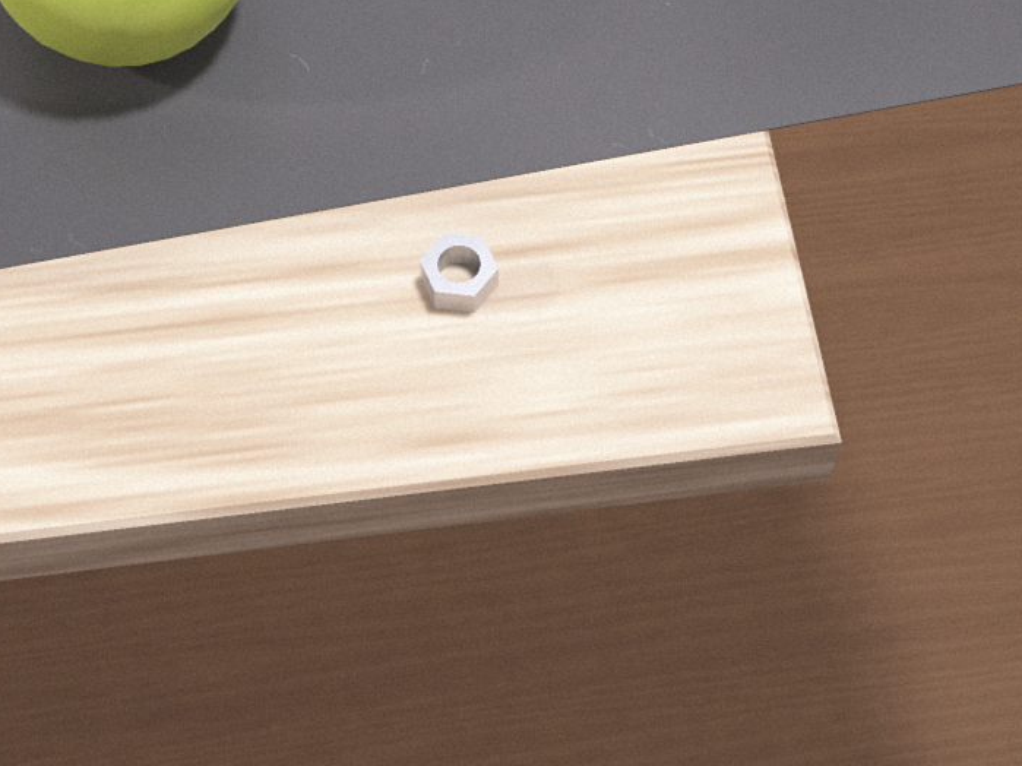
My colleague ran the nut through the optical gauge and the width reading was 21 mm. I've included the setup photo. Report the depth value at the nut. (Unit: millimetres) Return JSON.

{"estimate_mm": 585}

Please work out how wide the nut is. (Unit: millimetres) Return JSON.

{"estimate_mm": 21}

